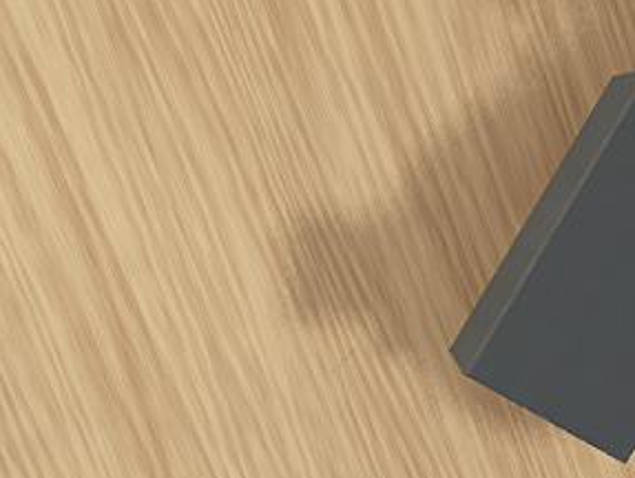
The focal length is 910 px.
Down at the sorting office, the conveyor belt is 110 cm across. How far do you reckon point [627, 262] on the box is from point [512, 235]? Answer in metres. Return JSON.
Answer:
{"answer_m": 0.03}
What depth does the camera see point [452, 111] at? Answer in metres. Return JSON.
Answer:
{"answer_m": 0.2}
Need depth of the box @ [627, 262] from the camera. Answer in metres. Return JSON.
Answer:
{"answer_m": 0.18}
